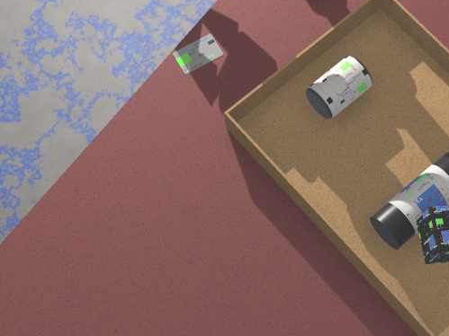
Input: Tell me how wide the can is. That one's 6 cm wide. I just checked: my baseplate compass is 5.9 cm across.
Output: 6 cm
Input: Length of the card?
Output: Roughly 7 cm
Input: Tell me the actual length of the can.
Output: Roughly 10 cm
